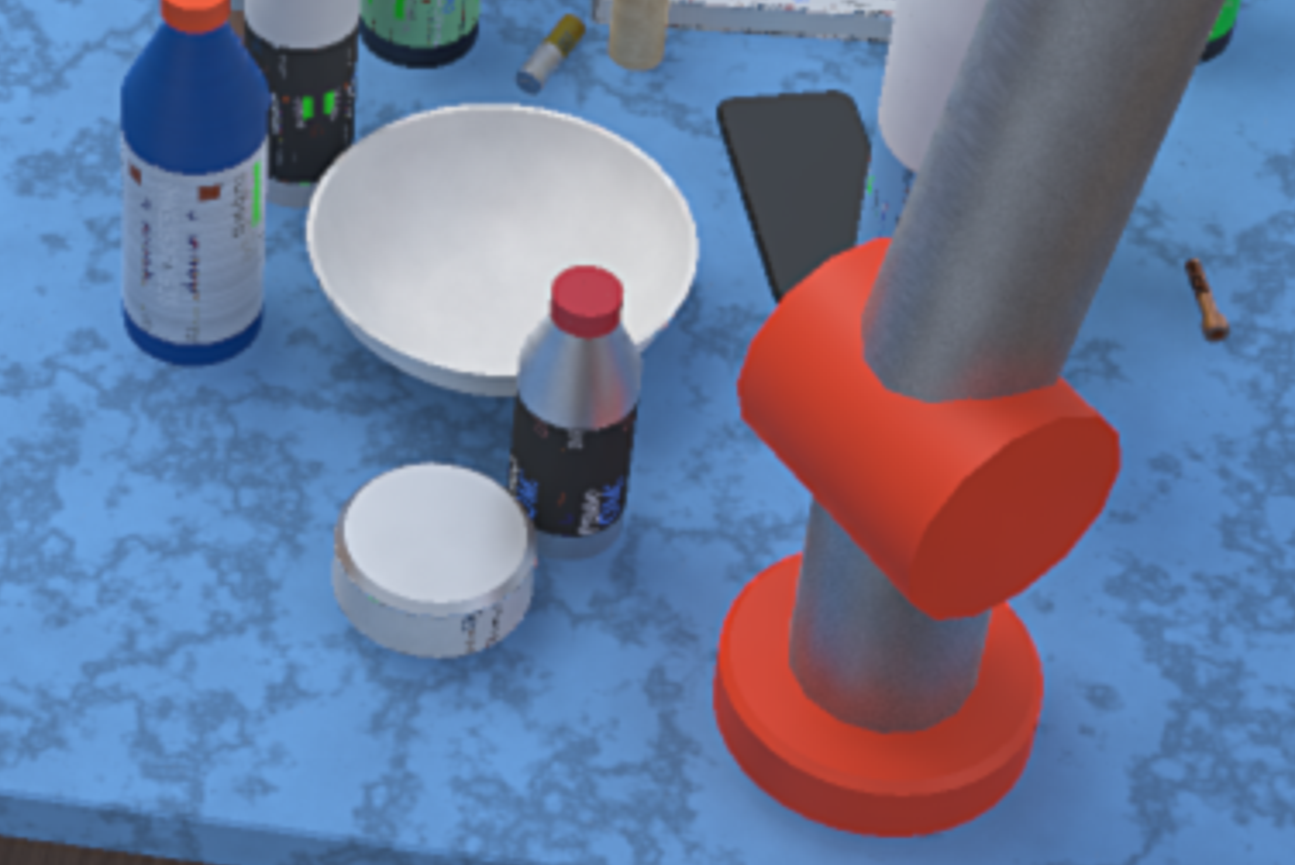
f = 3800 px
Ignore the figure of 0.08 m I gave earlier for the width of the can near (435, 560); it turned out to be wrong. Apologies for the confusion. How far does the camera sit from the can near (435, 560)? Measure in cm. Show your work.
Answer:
Real size ≈ 8.2 cm
Edge pixels: (335, 561), (532, 561)
Apparent size = 532 − 335 = 197 px
Distance = focal length × real size ÷ apparent size = 3800 × 8.2 ÷ 197 = 158.2 cm
